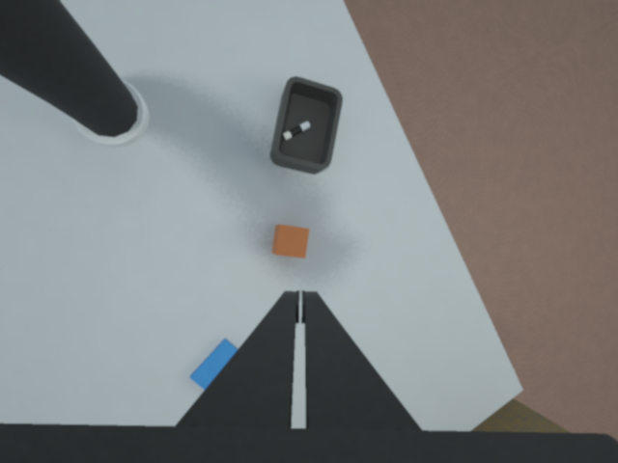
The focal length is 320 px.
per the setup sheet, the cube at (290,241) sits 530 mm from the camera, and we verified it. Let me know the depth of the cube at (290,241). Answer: 530 mm
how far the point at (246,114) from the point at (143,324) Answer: 404 mm
